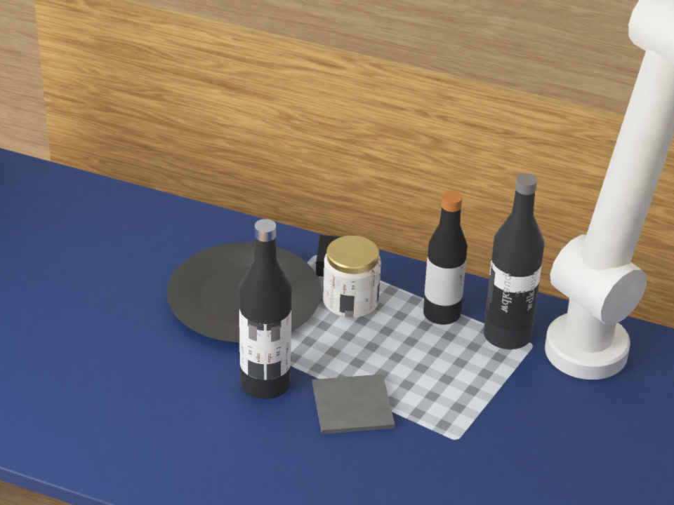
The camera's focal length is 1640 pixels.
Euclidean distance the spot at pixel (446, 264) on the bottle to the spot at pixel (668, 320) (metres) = 0.68
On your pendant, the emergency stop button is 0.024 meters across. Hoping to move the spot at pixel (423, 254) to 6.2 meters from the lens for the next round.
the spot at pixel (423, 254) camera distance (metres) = 3.15
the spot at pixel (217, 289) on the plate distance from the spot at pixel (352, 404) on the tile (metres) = 0.34
